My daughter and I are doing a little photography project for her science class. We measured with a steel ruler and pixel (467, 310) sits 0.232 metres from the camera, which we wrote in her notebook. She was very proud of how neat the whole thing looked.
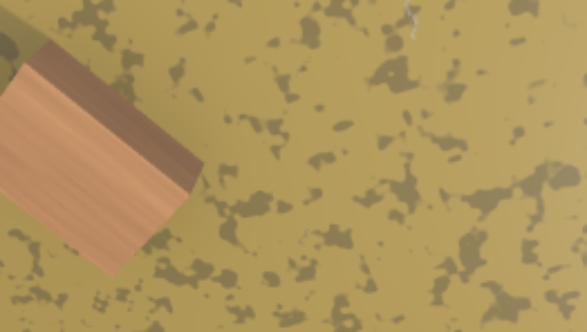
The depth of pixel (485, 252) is 0.224 metres.
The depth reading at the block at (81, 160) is 0.205 metres.
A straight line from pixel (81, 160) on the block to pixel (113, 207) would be 0.014 metres long.
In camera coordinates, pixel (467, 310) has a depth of 0.232 metres.
